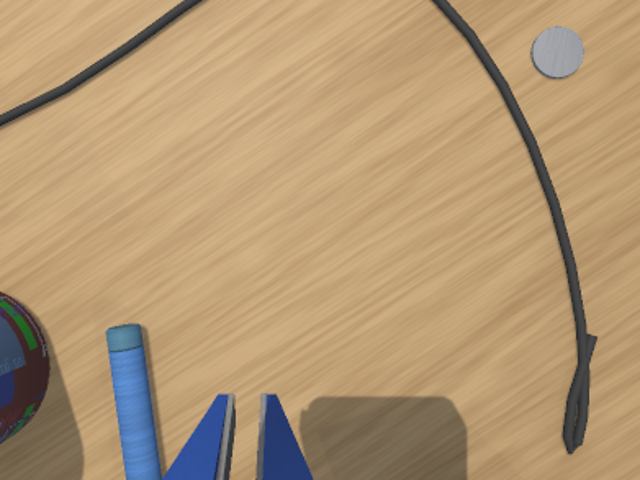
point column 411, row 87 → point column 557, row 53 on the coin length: 6.5 cm
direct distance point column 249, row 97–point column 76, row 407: 16.3 cm
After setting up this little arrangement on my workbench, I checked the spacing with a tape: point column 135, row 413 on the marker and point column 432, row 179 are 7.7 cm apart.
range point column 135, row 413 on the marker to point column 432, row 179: 7.7 cm
